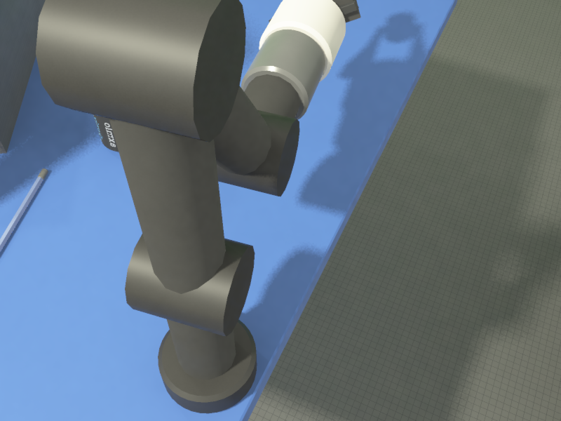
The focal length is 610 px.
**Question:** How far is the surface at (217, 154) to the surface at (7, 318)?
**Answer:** Straight line: 33 cm.

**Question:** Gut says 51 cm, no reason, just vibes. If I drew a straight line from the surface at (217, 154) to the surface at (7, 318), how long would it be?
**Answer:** My estimate is 33 cm.

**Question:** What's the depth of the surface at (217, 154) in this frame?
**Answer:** I'd say 40 cm.

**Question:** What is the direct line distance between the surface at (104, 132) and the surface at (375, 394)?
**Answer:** Straight line: 87 cm.

